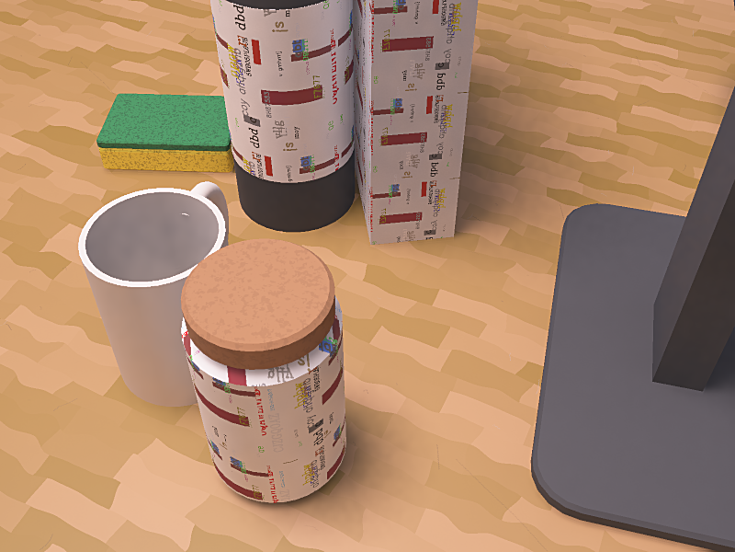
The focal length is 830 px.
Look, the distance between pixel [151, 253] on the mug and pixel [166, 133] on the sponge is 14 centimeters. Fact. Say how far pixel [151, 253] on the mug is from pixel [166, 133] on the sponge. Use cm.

14

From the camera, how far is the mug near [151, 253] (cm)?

42.2

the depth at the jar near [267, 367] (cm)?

30.7

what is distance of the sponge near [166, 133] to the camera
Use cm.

53.5

